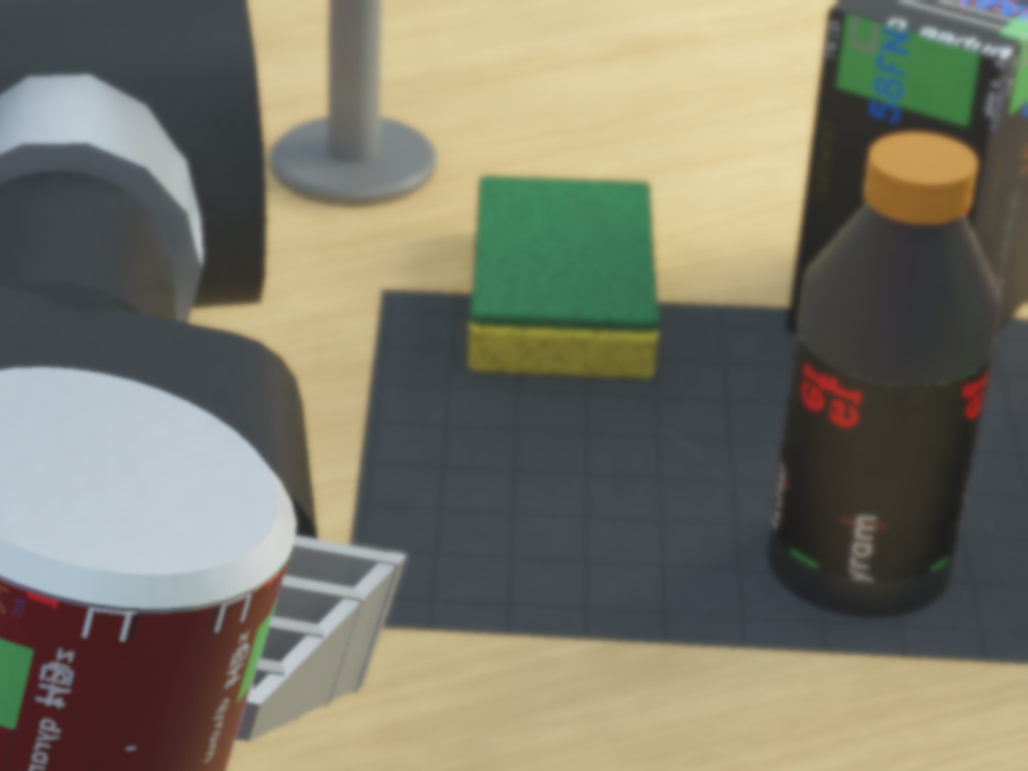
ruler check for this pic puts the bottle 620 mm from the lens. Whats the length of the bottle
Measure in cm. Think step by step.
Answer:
Distance from the camera = 62.0 cm (your figure)
Opposite edges: (848, 616), (928, 136)
Span in the image = sqrt((928 - 848)**2 + (616 - 136)**2) = 487 px
Focal length ~ 2580 px
True span = distance from the camera * span in the image / focal length = 62.0 * 487 / 2580 = 11.7 cm
